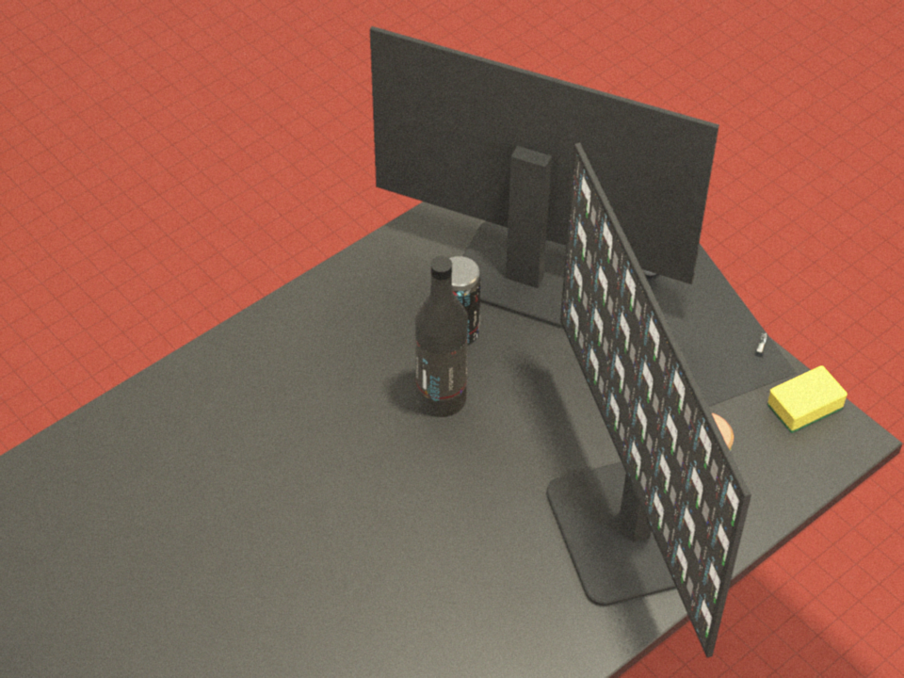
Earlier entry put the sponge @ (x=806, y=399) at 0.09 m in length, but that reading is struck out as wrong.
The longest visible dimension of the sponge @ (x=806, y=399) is 0.11 m.
